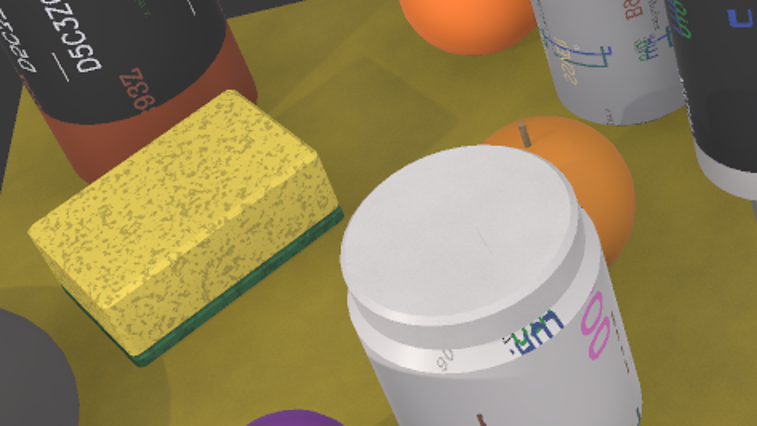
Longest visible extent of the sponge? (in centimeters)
10.7 cm
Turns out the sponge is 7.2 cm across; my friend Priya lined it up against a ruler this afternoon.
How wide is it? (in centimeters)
7.2 cm
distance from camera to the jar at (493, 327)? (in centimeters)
48.2 cm
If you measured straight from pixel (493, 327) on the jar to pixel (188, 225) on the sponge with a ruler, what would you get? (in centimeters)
18.9 cm
